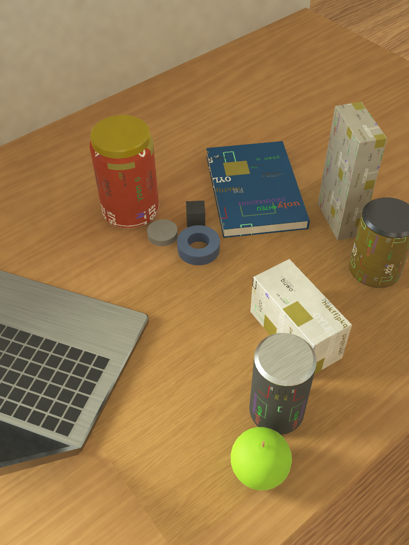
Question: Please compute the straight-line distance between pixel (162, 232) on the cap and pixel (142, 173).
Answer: about 9.9 cm

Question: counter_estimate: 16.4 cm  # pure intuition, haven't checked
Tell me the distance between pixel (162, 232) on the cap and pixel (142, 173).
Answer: about 9.9 cm

